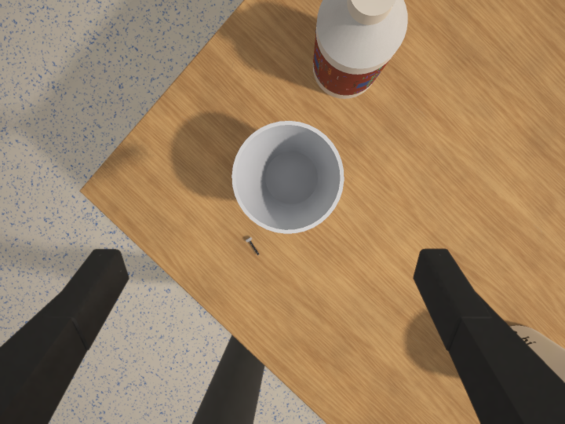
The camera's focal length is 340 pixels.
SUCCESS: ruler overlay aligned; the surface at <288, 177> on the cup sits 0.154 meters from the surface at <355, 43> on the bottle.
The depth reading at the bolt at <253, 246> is 0.371 meters.
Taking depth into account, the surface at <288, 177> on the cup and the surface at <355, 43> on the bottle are 0.154 meters apart.
